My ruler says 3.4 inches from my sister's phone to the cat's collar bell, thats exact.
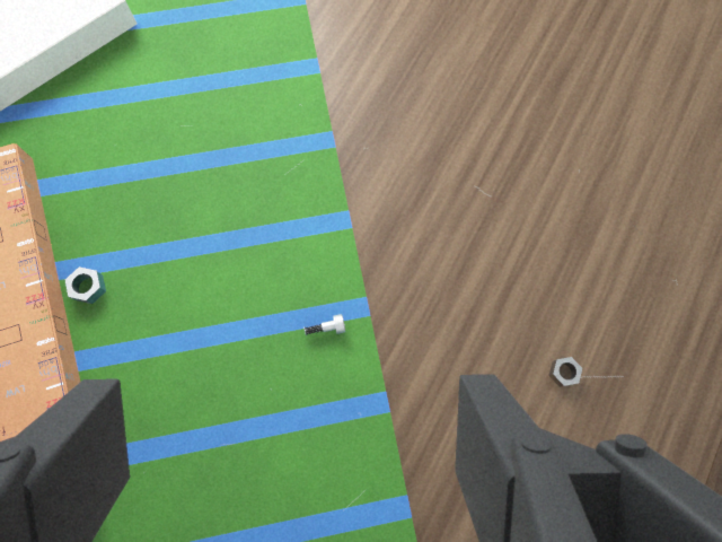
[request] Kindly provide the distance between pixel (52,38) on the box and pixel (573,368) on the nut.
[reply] 15.8 inches.
